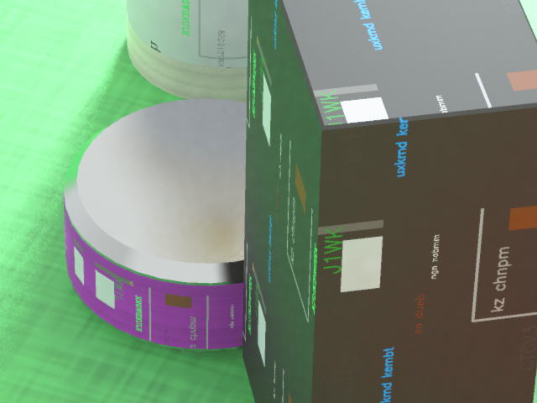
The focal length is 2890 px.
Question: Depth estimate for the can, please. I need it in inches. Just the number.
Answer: 33.4

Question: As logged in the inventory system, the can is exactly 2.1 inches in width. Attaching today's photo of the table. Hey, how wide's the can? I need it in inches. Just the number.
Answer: 2.1

